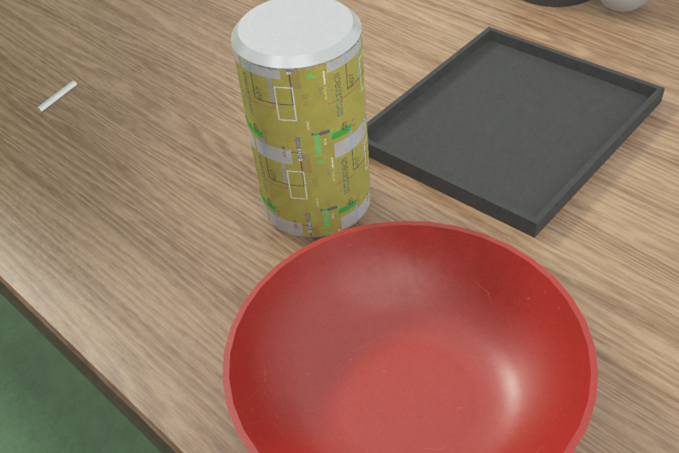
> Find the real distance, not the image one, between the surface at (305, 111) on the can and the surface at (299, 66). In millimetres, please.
~26 mm
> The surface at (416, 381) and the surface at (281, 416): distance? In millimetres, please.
~69 mm
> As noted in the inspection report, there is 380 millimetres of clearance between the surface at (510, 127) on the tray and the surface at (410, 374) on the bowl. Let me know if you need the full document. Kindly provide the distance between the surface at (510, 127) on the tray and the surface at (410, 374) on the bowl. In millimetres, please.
380 mm
